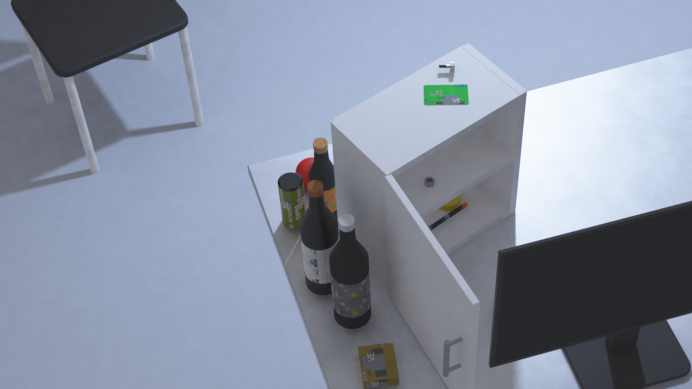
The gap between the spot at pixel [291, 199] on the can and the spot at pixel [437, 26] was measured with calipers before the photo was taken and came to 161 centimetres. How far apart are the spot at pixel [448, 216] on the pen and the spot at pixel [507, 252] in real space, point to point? 48 centimetres
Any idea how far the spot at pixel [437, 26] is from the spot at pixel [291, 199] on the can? 161 centimetres
